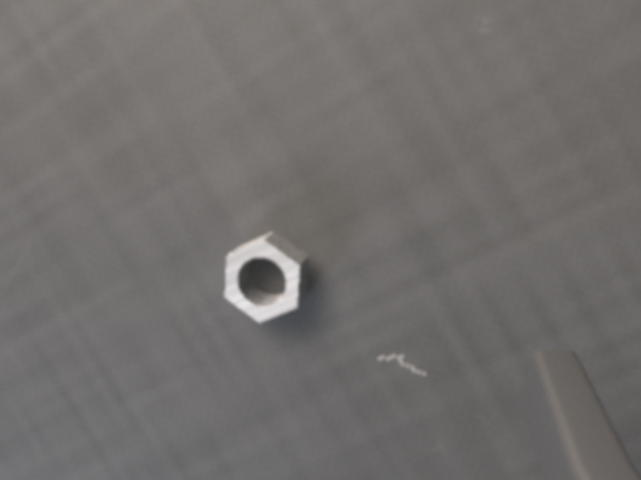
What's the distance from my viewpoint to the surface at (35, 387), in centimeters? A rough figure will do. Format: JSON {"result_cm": 21}
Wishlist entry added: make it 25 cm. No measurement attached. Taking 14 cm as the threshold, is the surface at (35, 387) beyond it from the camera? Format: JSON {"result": true}
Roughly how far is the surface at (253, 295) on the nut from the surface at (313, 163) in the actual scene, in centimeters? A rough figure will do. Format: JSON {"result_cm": 3}
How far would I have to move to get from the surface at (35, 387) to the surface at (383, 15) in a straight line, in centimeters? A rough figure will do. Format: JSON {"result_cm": 12}
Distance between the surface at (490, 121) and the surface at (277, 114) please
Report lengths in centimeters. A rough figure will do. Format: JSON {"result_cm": 4}
